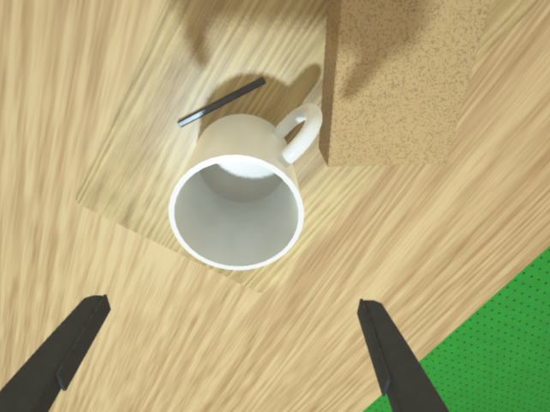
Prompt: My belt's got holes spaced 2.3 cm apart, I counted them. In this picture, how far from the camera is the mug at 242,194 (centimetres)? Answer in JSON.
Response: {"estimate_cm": 28.6}

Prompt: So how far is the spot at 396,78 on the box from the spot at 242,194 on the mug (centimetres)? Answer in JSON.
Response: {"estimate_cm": 15.1}

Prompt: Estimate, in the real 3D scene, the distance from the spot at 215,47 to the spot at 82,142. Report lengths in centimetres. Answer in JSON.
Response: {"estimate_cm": 13.4}

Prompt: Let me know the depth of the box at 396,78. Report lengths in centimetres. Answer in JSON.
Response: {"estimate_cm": 20.7}

